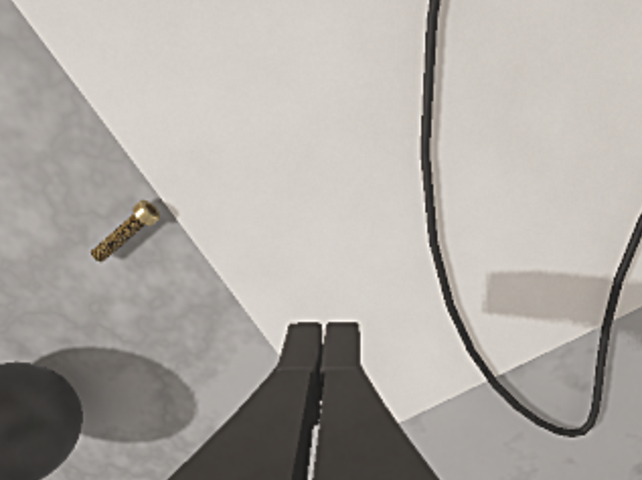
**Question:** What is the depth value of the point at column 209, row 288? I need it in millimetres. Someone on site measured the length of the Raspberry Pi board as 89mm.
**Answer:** 196mm or so.

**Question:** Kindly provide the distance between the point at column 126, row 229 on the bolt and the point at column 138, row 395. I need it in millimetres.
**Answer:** They're about 81mm apart.

